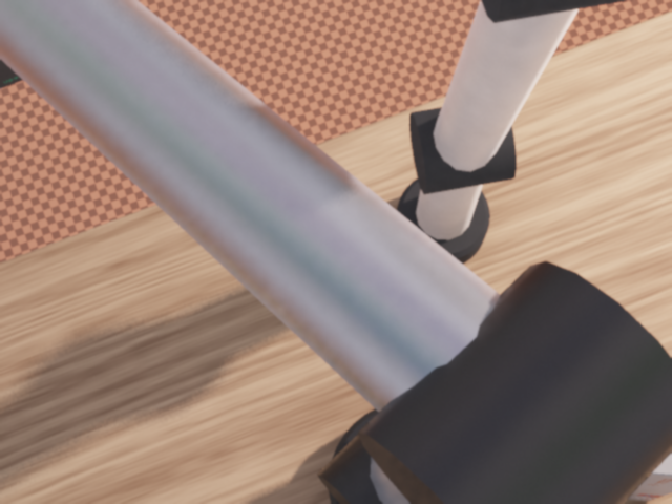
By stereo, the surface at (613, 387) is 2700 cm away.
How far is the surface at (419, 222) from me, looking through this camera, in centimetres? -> 101.6 cm.
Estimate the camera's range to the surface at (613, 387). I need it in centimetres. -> That 2700 cm doesn't fit this picture. I'd estimate 48.9 cm.
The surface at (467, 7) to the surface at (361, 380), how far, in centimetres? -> 168.7 cm.
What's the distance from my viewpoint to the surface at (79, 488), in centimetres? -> 100.1 cm.
